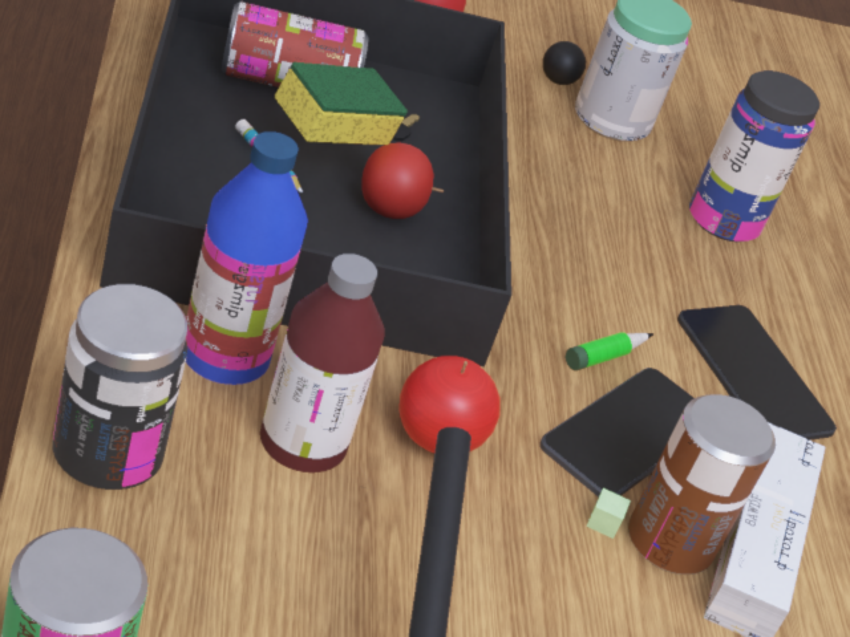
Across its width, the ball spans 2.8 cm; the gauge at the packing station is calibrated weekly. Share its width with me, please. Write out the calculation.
Real size ≈ 2.8 cm (from the question)
No estimate is needed, so the answer is 2.8 cm.
